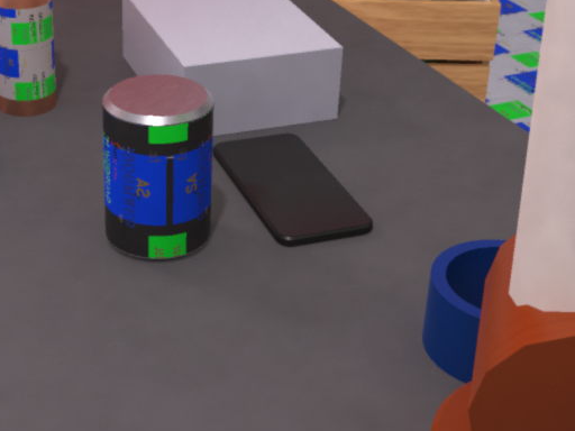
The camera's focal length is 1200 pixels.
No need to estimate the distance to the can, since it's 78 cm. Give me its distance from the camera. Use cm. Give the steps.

Depth = 78.0 cm (from the question)
There's nothing to calculate: the depth is 78.0 cm.
